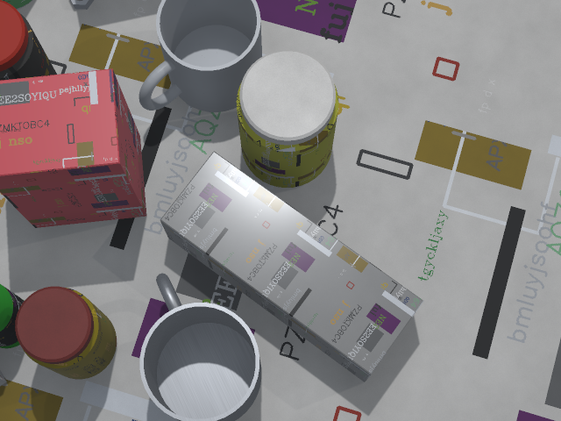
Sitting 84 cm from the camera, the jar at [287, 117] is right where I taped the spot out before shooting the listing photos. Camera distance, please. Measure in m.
0.84
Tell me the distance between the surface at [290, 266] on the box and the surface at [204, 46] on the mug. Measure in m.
0.238
